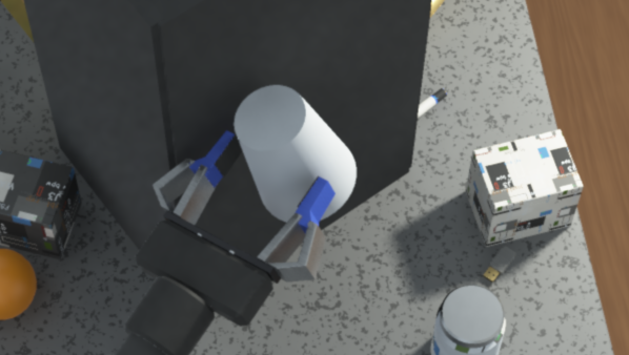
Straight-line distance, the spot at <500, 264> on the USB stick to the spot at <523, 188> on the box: 0.09 m.
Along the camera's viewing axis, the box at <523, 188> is 1.7 m out.
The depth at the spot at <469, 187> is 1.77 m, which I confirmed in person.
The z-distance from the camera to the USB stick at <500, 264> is 1.74 m.
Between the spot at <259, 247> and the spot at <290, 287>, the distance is 0.07 m.
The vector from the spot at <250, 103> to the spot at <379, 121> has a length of 0.29 m.
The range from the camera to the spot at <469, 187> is 1.77 m.
